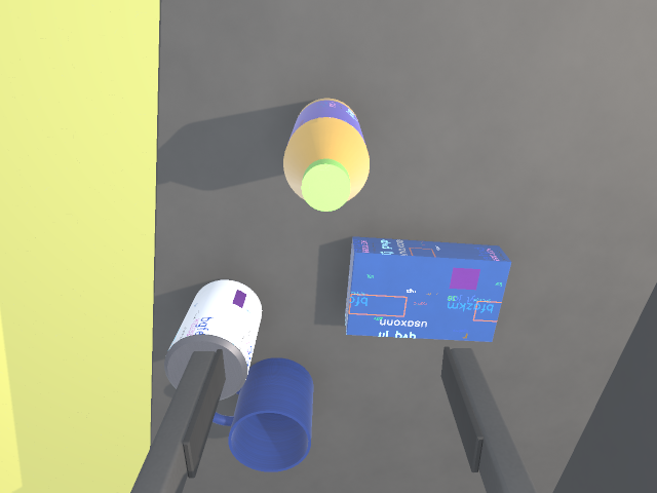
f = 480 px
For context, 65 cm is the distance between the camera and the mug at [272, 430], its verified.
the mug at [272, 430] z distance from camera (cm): 65
